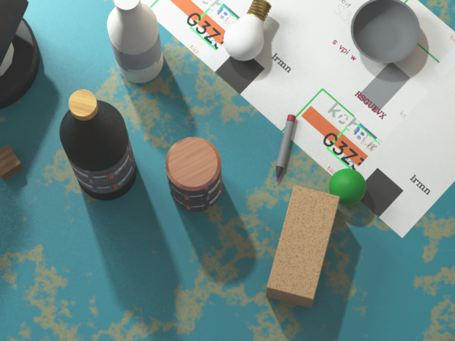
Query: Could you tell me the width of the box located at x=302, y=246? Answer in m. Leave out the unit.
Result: 0.06
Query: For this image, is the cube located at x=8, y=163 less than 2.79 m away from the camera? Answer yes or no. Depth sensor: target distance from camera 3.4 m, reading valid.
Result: no
